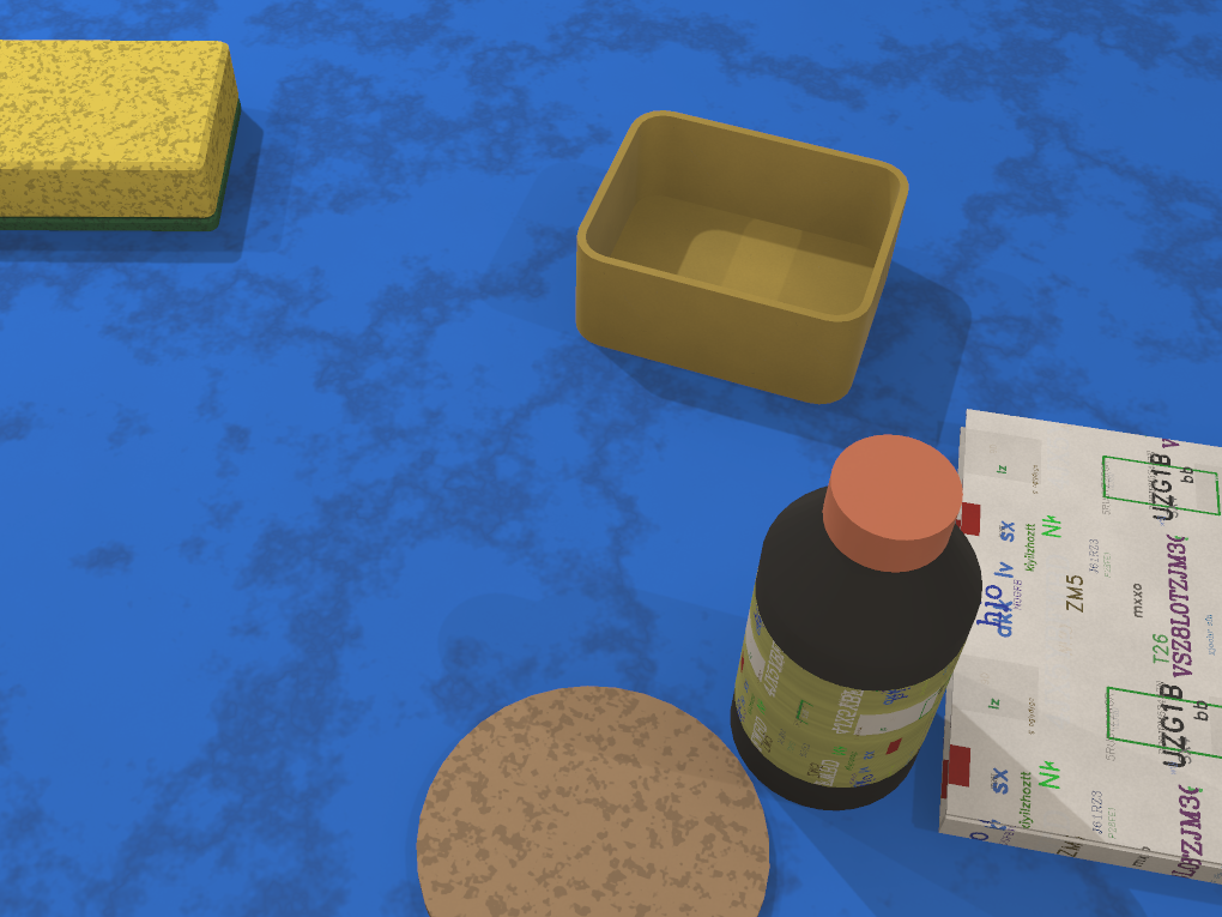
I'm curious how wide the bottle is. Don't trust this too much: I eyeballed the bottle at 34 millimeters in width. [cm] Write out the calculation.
Distance ≈ 37.2 cm
Endpoints: (756, 580), (956, 662)
Size in the image = √((956 − 756)² + (662 − 580)²) = 216 px
Focal length ≈ 1530 px
Actual size = distance × size in the image ÷ focal length = 37.2 × 216 ÷ 1530 = 5.3 cm
